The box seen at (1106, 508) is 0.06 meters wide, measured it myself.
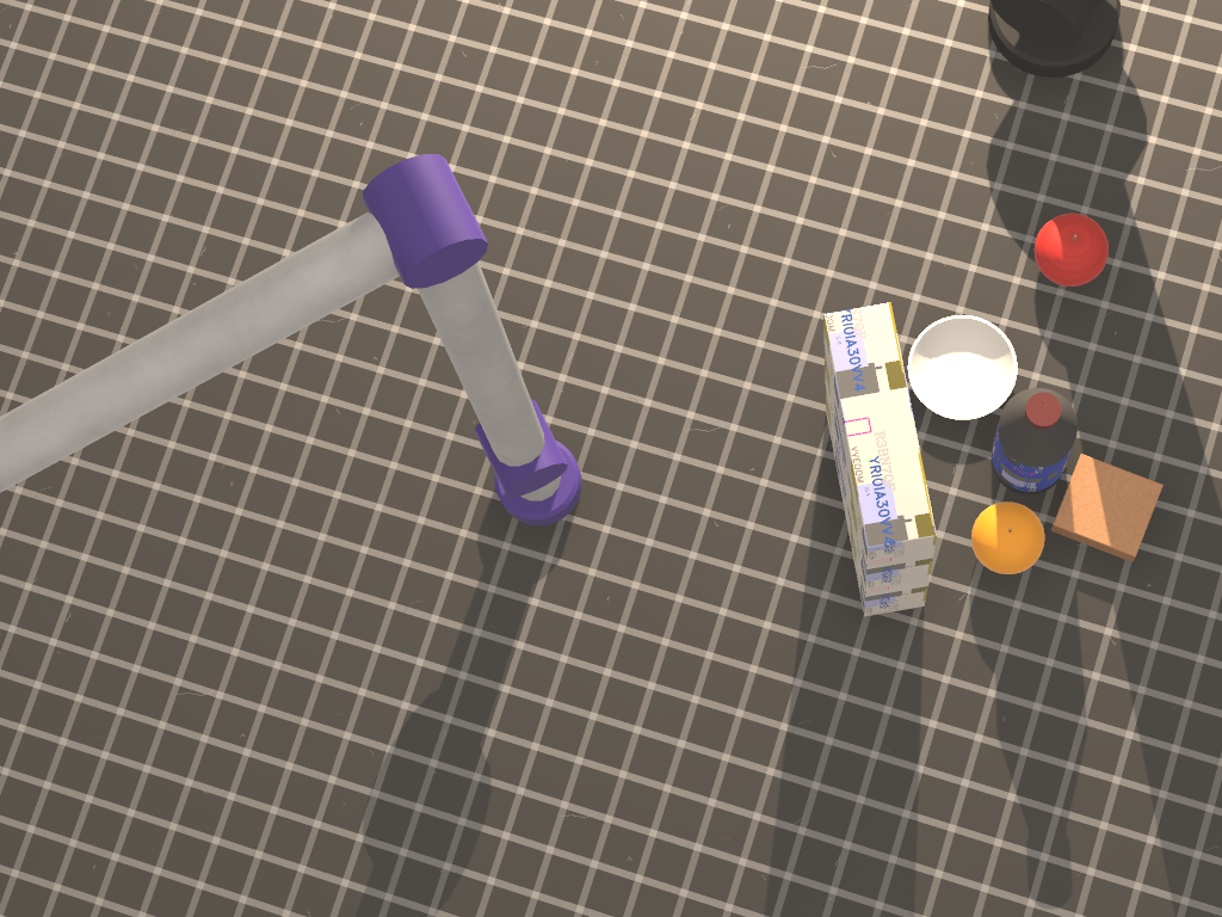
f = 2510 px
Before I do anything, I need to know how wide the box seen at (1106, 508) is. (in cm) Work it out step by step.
Actual size ≈ 6.0 cm (from the question)
Answer: 6.0 cm
